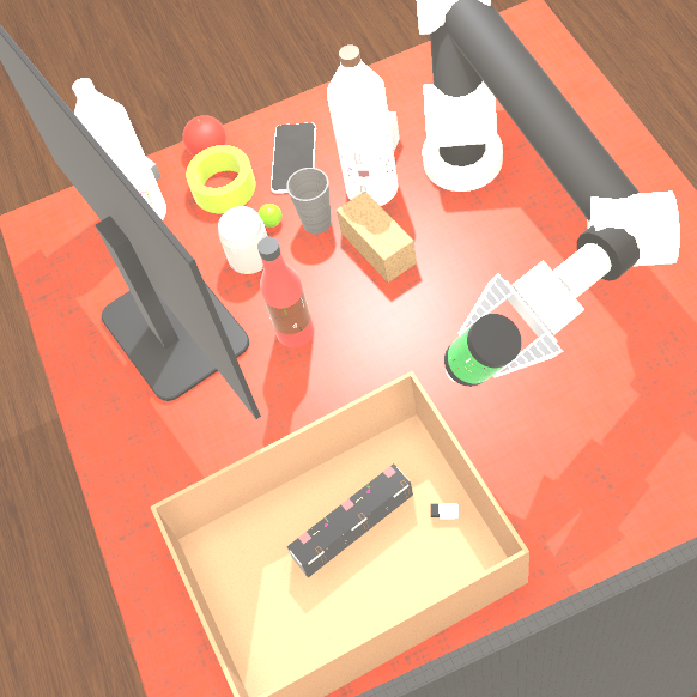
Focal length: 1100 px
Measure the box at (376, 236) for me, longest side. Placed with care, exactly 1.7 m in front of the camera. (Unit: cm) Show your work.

Distance = 170.0 cm (from the question)
Edge pixels: (346, 204), (407, 269)
Size in the image = √((407 - 346)² + (269 - 204)²) = 89 px
Actual size = distance · size in the image / focal length = 170.0 · 89 / 1100 = 13.8 cm
